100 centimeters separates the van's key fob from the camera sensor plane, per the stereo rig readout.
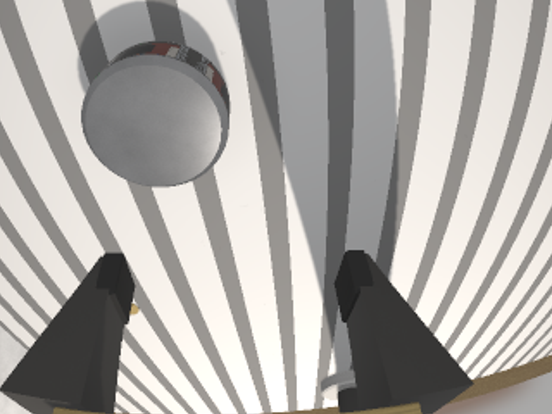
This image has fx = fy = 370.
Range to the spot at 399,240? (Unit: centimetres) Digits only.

31.6

